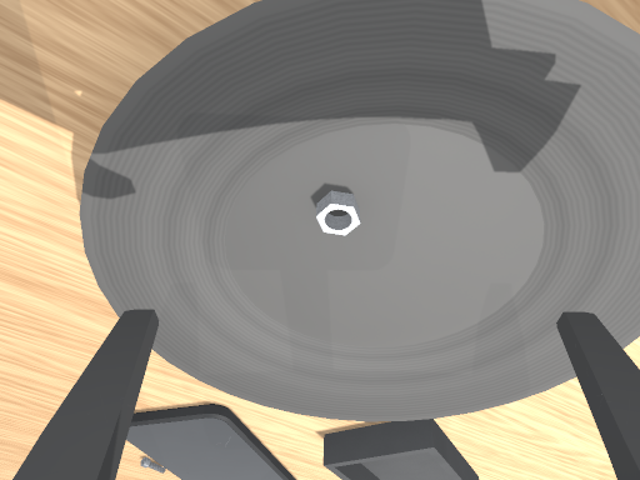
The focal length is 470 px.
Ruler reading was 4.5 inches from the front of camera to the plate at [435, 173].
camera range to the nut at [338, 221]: 4.9 inches
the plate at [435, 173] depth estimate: 4.5 inches
